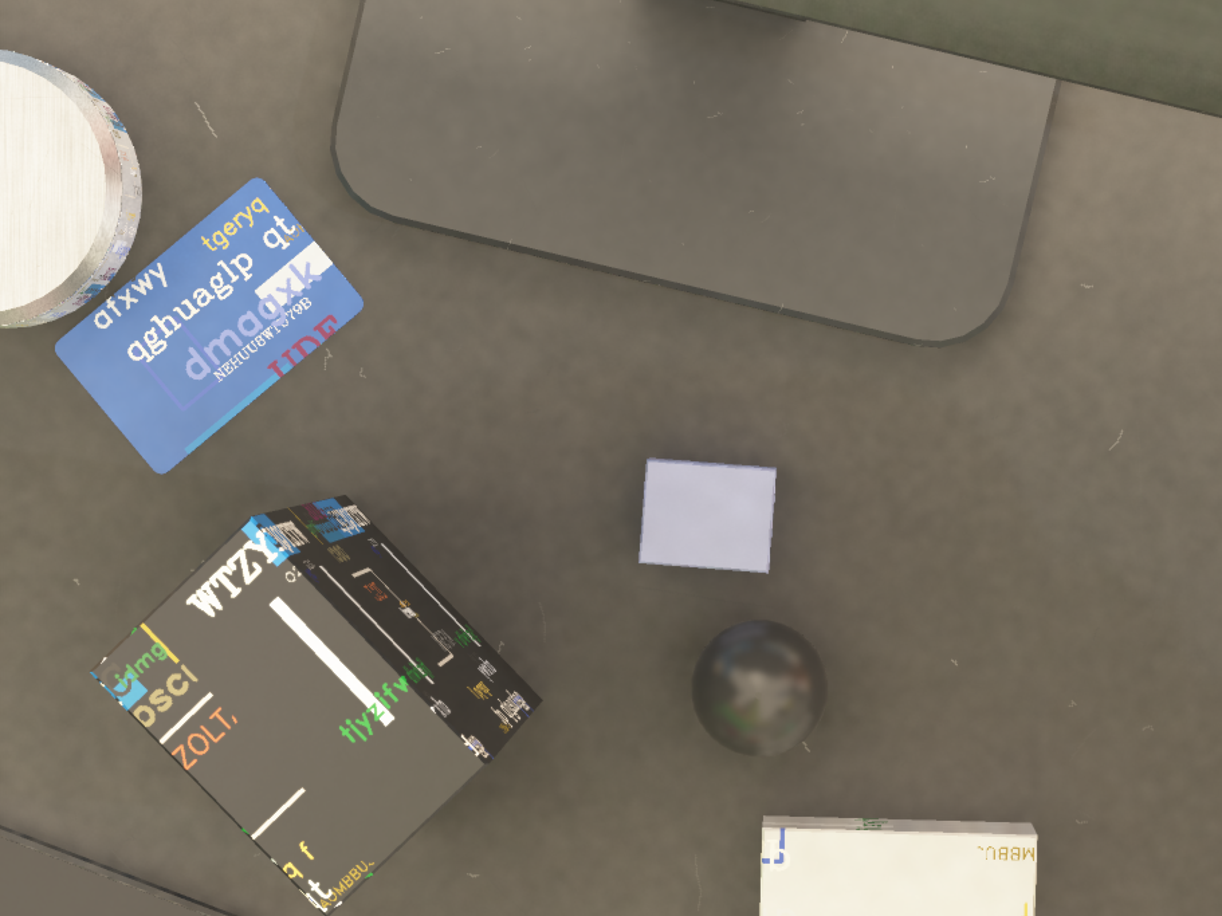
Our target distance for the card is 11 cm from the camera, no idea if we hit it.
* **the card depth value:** 92 cm.
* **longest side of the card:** 9 cm.
